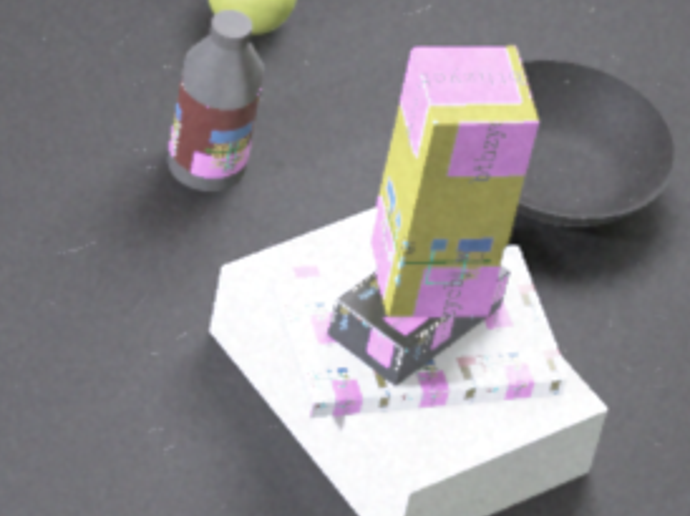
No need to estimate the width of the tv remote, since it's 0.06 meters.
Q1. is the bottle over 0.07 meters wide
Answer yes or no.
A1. no

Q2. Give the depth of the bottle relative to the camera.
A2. 3.02 meters

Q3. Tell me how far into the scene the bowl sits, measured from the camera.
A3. 3.16 meters

